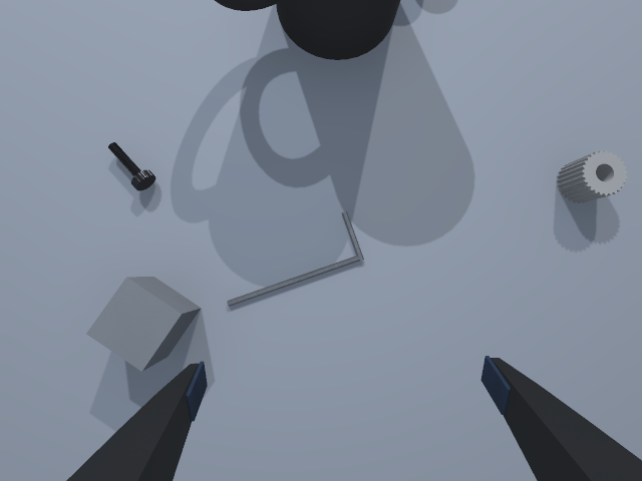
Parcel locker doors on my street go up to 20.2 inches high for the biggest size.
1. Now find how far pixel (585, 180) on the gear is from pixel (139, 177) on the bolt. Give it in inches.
Approximately 9 inches.
